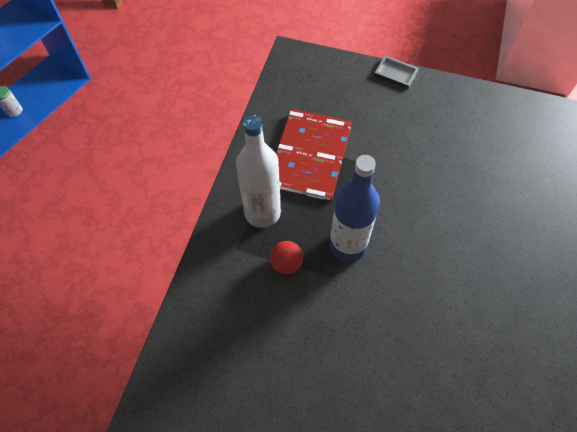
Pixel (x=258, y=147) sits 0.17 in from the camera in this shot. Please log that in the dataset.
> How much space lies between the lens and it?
It looks closer to 34.6 in, so I'd double-check that 0.17 in.
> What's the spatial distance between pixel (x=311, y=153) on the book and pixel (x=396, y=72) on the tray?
~13 in
